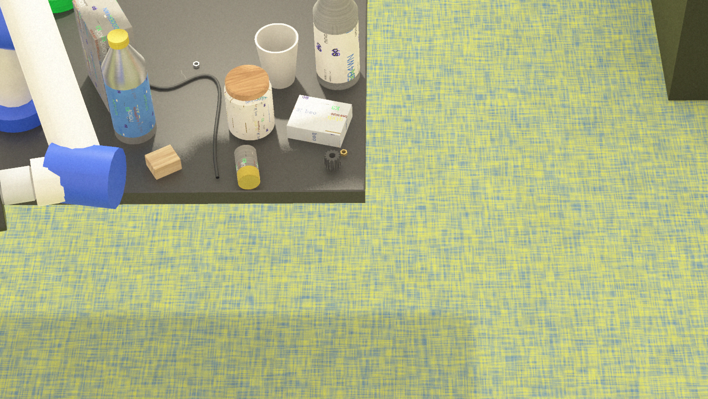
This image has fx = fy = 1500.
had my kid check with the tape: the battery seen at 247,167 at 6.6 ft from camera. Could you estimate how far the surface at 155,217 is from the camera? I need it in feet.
9.3 ft
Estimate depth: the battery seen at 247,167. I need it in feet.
6.6 ft
